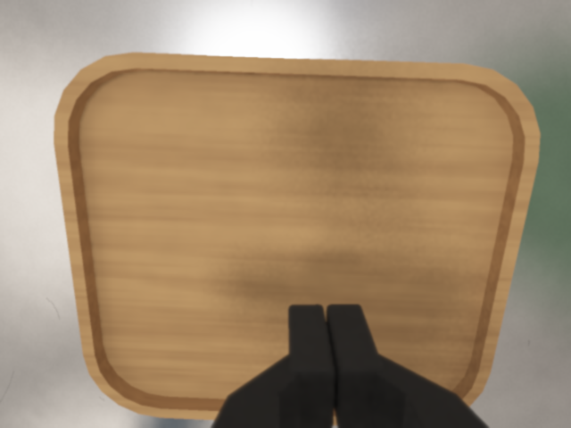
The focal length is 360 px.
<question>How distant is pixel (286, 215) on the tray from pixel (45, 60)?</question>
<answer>115 millimeters.</answer>
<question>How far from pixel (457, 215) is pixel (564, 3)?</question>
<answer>87 millimeters.</answer>
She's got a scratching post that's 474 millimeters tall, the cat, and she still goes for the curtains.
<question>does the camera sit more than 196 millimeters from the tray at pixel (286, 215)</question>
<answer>No.</answer>
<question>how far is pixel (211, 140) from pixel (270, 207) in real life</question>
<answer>37 millimeters.</answer>
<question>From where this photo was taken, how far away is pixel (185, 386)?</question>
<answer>183 millimeters.</answer>
